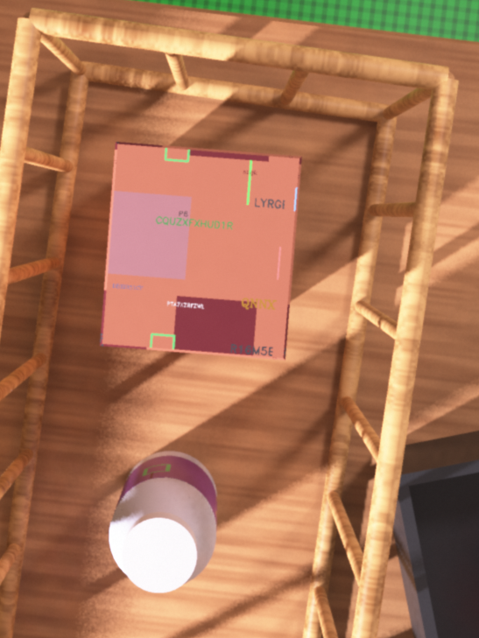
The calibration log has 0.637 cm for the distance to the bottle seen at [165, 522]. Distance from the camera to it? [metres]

Roughly 0.637 m. The 0.637 cm figure must have the wrong number or unit.

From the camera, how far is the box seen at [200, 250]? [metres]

It's 0.534 m away.

